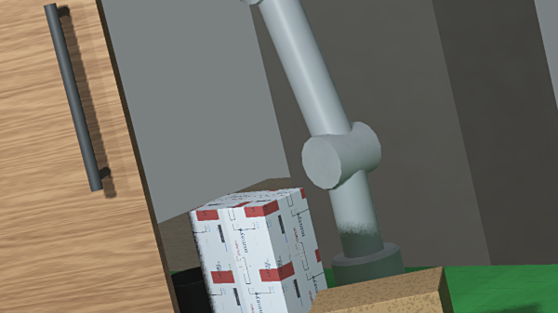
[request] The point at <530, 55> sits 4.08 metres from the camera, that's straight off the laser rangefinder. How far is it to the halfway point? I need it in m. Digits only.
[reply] 2.04
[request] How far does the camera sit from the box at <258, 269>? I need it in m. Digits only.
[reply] 1.54
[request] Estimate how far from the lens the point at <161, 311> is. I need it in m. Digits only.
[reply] 1.49
